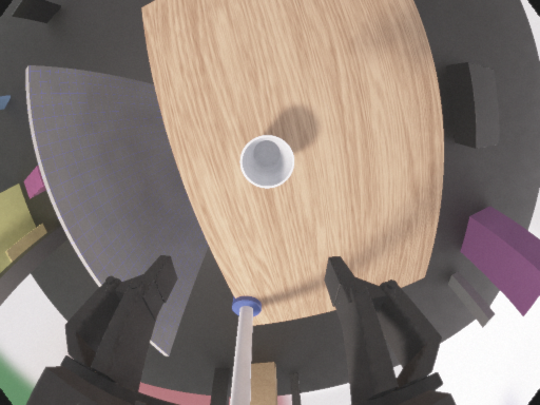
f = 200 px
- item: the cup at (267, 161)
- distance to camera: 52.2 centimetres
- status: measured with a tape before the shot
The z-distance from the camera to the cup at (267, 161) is 52.2 centimetres.
